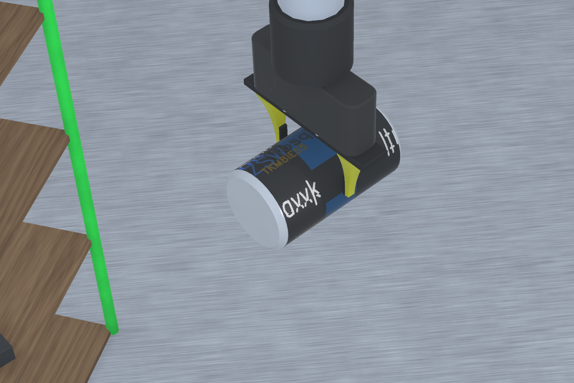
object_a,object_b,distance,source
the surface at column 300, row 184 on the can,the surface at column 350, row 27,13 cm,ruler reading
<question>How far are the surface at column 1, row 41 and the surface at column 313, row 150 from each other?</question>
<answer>About 70.6 cm</answer>
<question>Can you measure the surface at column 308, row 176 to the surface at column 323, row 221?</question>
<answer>About 121 cm</answer>
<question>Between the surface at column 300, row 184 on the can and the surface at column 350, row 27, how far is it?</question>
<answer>13 cm</answer>
